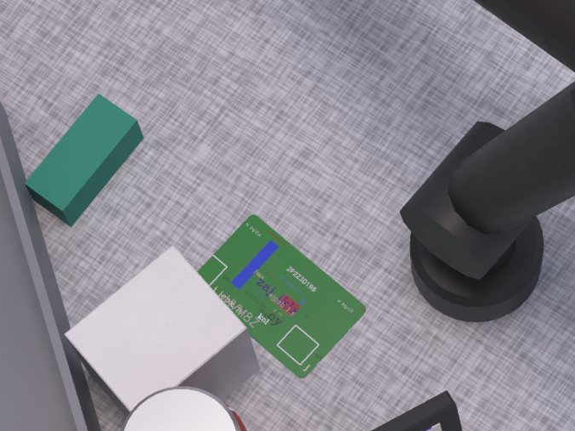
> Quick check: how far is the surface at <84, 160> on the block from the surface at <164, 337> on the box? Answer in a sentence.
The surface at <84, 160> on the block and the surface at <164, 337> on the box are 141 millimeters apart.
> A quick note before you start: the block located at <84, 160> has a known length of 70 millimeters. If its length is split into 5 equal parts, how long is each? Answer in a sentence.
It works out to 14 millimeters.
